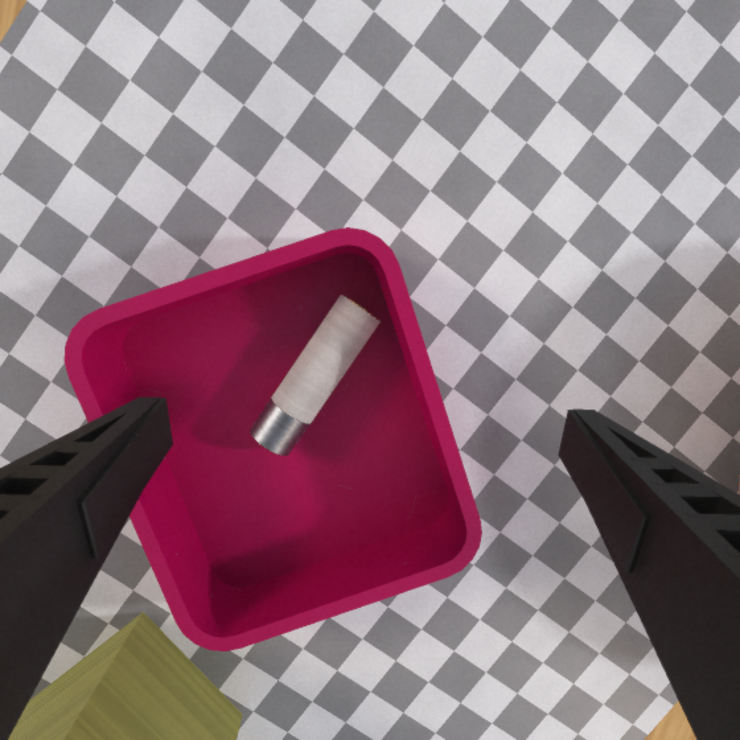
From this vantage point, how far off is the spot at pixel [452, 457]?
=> 14.2 centimeters
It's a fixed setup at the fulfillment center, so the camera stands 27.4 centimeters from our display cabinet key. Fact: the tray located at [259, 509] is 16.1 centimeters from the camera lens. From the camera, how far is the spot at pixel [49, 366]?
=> 15.4 centimeters
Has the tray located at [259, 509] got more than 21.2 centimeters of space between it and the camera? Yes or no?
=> no
